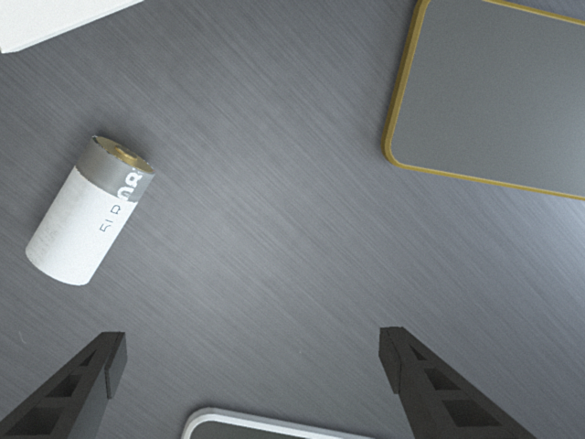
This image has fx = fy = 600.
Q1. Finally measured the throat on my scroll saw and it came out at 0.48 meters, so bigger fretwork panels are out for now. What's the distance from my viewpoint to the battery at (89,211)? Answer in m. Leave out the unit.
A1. 0.207

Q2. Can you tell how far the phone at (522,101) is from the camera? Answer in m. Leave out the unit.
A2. 0.249

